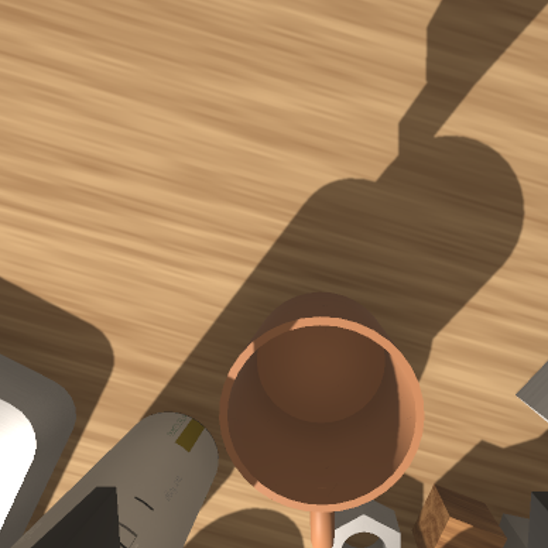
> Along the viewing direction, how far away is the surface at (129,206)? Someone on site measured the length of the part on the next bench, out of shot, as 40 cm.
24.3 cm
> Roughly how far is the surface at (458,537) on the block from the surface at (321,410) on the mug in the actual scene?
9.2 cm
